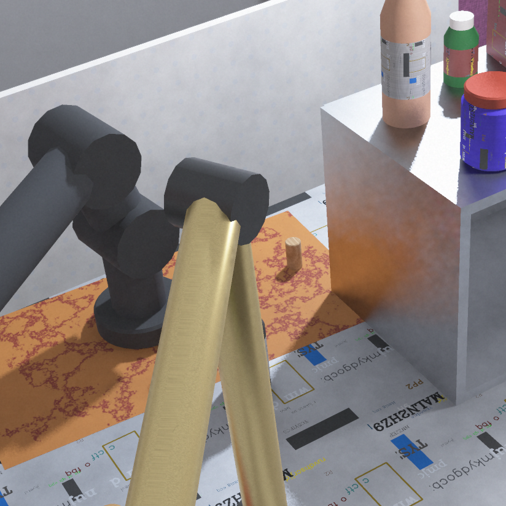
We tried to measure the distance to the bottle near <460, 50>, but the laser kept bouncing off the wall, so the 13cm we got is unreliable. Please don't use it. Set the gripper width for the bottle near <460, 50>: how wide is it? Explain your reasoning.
Distance from the camera ≈ 144.6 cm
Opposite edges: (443, 49), (478, 49)
Apparent size = 478 - 443 = 35 px
Focal length ≈ 1140 px
True size = distance from the camera × apparent size / focal length = 144.6 × 35 / 1140 = 4.4 cm
